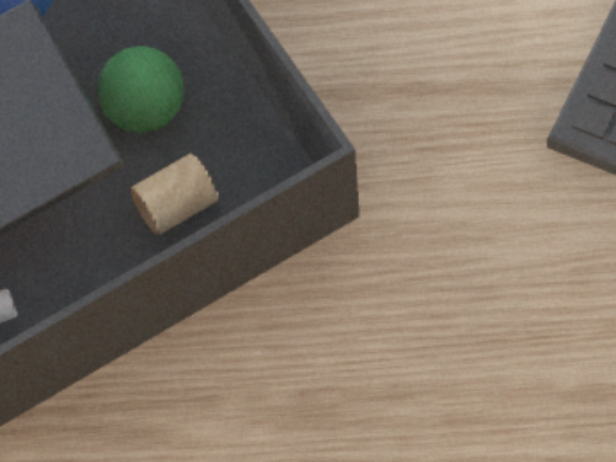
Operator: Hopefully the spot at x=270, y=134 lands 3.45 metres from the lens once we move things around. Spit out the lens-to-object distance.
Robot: 2.05 metres
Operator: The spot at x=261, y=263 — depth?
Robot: 2.01 metres
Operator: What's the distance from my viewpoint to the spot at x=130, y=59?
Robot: 2.03 metres
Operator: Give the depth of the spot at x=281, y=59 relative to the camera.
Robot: 1.99 metres
